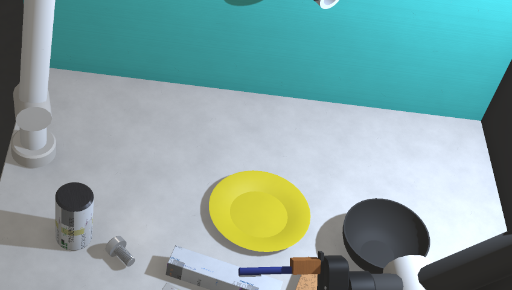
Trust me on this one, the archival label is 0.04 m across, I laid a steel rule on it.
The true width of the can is 0.06 m.
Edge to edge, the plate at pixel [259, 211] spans 0.2 m.
